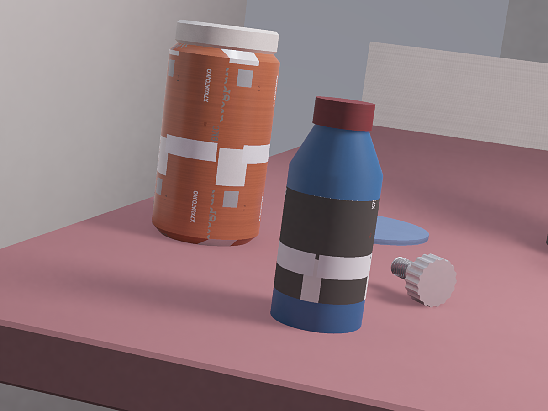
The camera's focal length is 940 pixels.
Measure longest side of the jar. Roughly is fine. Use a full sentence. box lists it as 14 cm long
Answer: The true length of the jar, not its pixel size, is 14 cm.
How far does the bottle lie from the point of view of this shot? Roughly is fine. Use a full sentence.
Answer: The distance between the lens and the bottle is 45 cm.
